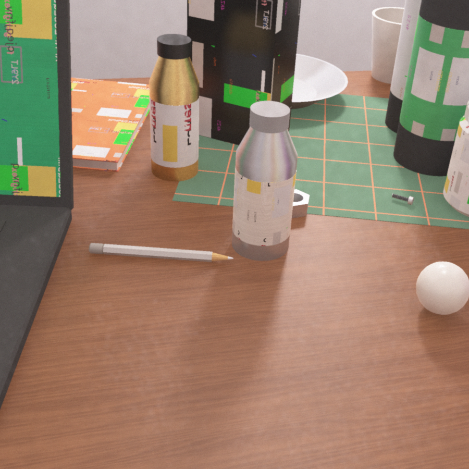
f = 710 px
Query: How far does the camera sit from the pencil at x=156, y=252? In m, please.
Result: Estimated at 0.57 meters.
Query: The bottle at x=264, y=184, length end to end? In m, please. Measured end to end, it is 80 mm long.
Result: 0.08 meters.
